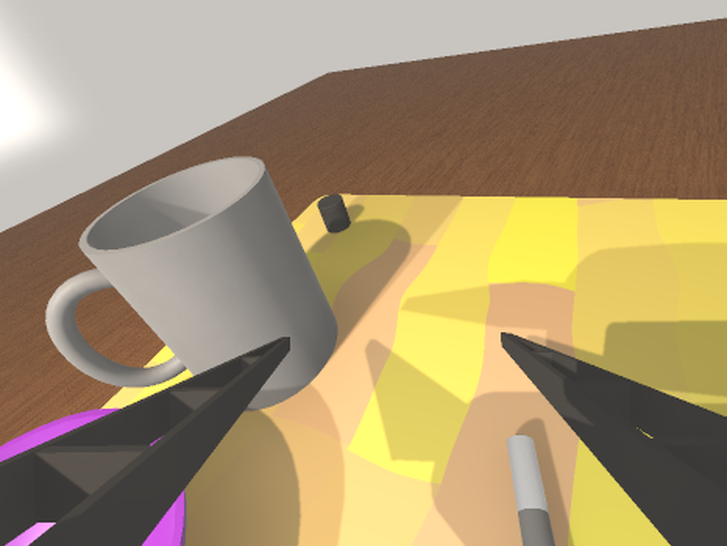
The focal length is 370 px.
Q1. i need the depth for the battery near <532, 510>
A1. The battery near <532, 510> sits about 13.2 cm away.

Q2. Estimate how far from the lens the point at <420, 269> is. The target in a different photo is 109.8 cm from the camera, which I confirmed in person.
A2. 25.8 cm.

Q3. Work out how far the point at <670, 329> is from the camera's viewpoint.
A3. 17.3 cm or so.

